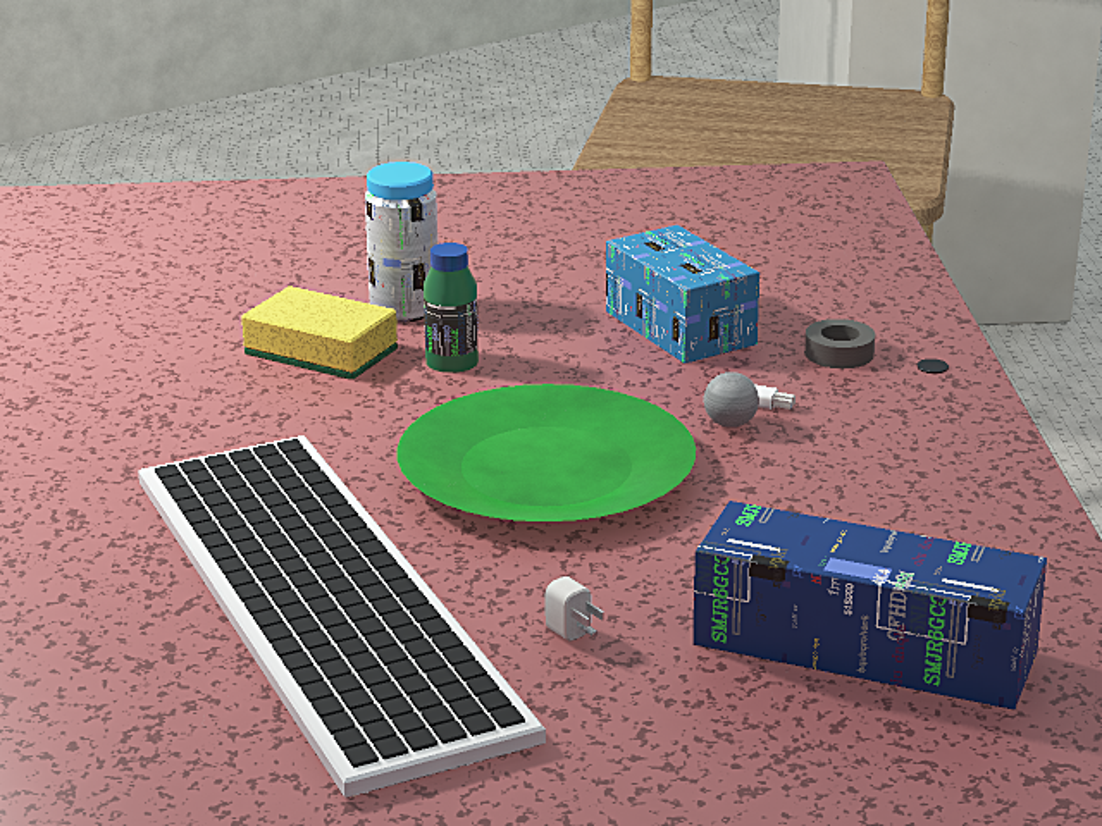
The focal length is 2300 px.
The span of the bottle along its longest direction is 0.11 m.
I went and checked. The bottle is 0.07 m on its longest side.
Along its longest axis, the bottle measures 0.07 m.
